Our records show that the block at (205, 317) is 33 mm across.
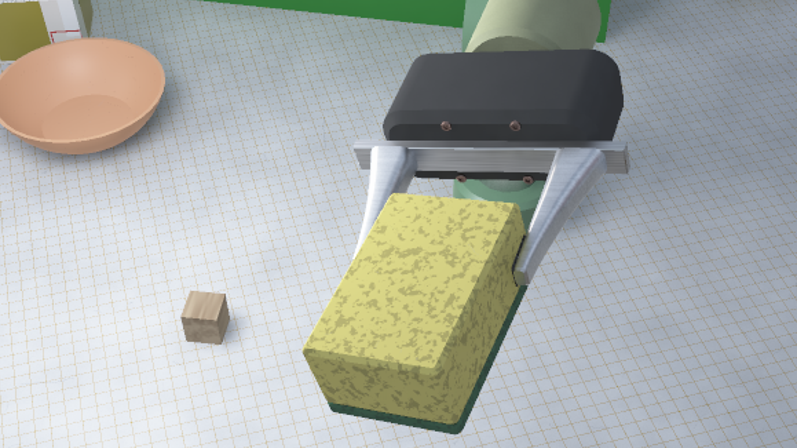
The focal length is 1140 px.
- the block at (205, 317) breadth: 33 mm
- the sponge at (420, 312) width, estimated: 73 mm
